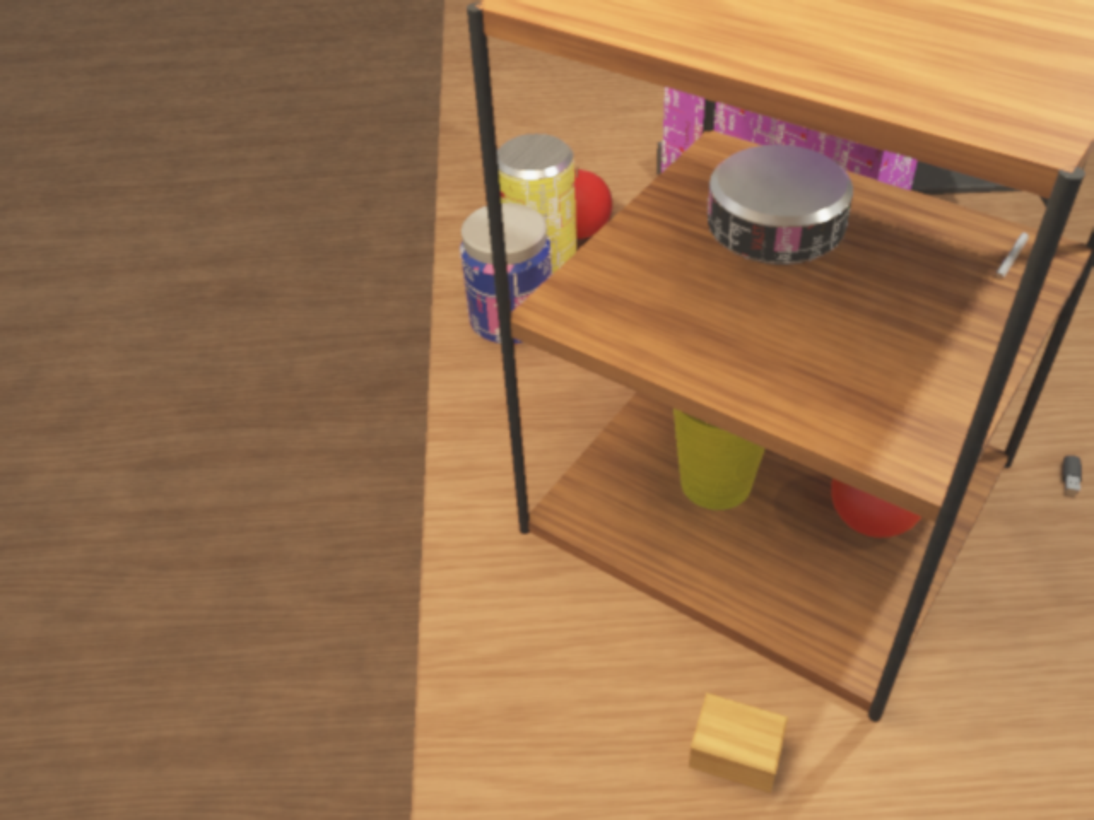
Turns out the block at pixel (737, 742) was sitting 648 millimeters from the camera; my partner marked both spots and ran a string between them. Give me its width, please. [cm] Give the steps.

Distance = 64.8 cm, as given
Edge pixels: (697, 730), (779, 754)
Apparent size = √((779 - 697)² + (754 - 730)²) = 85 px
Focal length ≈ 1050 px
Real size = distance × apparent size / focal length = 64.8 × 85 / 1050 = 5.2 cm
